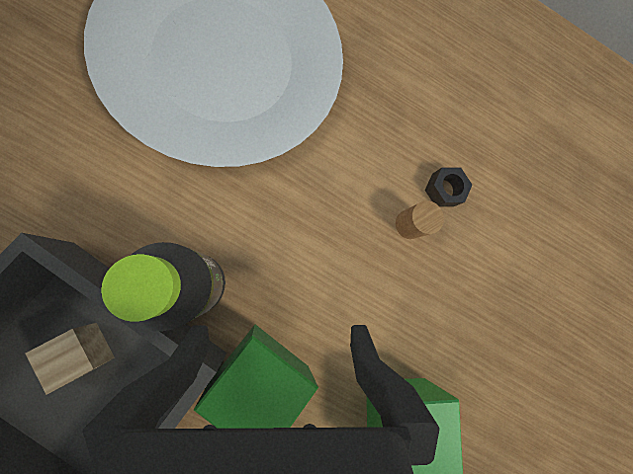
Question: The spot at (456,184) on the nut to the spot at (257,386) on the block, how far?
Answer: about 237mm

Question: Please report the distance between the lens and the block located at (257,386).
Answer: about 196mm

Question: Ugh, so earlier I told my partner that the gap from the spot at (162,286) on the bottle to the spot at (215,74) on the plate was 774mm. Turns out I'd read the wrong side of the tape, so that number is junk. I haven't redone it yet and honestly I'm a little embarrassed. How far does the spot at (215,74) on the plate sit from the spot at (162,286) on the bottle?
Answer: about 208mm

